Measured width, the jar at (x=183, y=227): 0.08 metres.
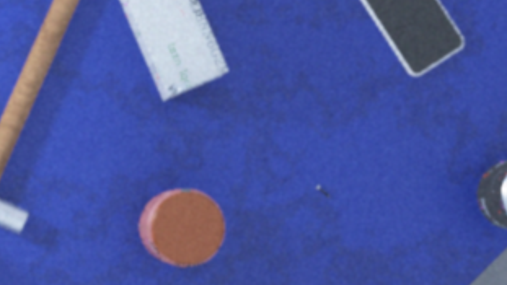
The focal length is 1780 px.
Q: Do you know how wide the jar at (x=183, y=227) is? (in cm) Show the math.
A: True span = 8.0 cm (your figure)
So the width is 8.0 cm.
